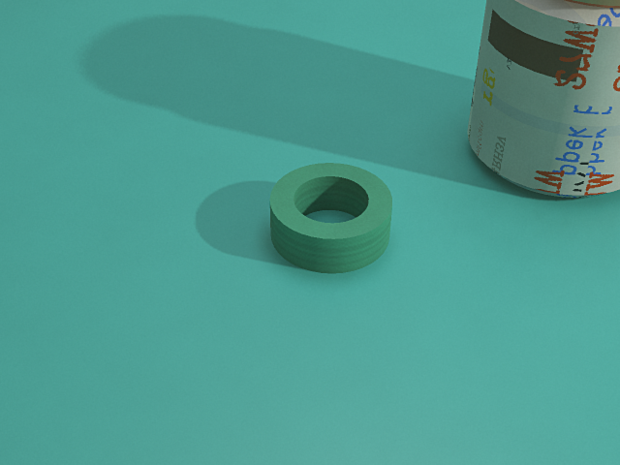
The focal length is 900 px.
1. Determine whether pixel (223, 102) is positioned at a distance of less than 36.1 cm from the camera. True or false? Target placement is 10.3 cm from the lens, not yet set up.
False
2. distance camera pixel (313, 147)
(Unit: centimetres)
44.3
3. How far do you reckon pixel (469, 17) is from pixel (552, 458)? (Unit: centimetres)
32.1
